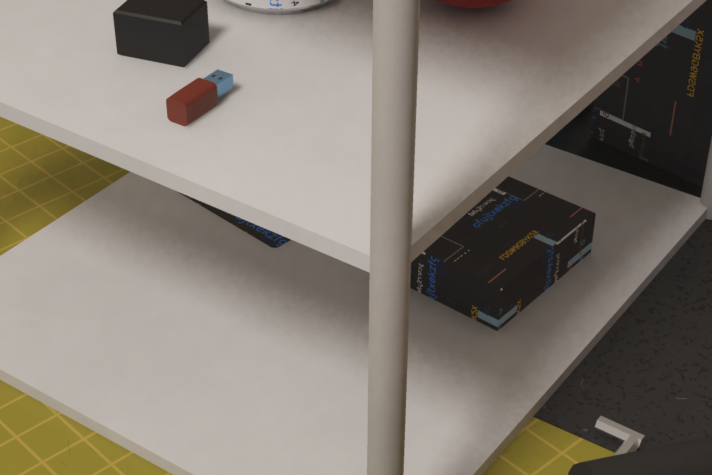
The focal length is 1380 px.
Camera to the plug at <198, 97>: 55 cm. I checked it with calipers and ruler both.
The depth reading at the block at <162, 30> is 58.3 cm.
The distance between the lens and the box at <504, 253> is 71 cm.
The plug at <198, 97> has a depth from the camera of 55 cm.
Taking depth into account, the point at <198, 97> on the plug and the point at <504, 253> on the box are 22.1 cm apart.
